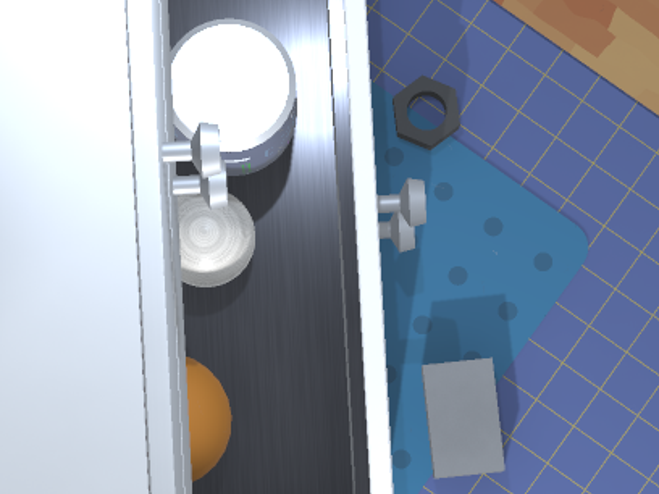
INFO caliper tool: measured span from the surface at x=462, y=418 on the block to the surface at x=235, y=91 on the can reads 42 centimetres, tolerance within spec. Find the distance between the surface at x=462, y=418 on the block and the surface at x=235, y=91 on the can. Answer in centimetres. 42 cm.
